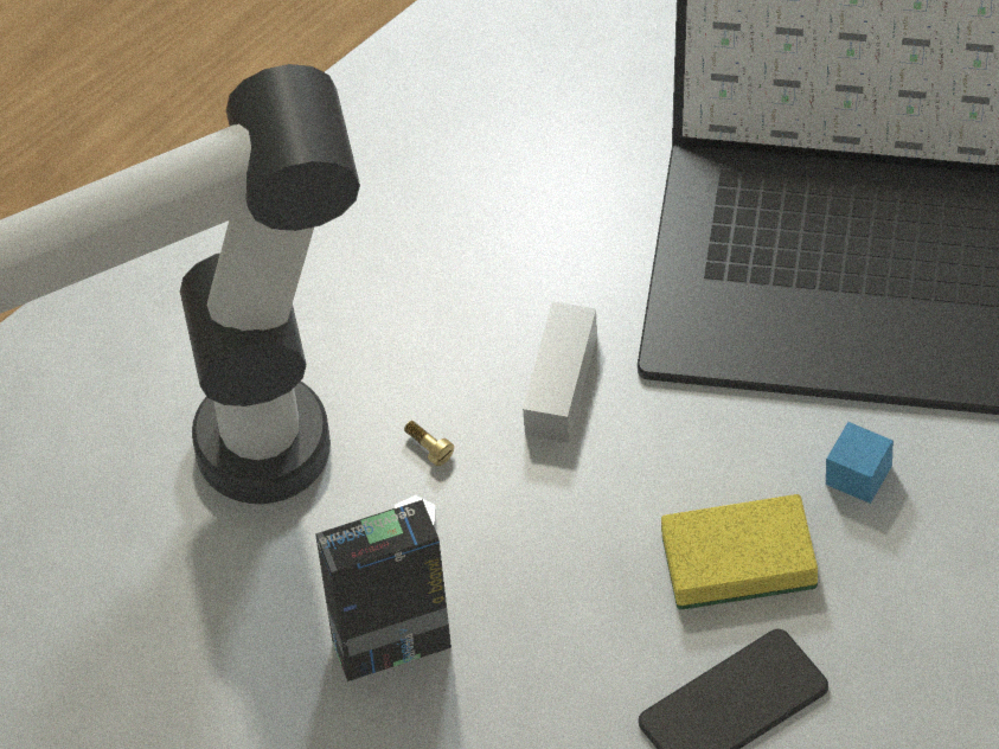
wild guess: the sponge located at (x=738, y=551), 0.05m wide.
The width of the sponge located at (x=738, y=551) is 0.08m.
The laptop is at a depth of 3.86m.
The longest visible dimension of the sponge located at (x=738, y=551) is 0.12m.
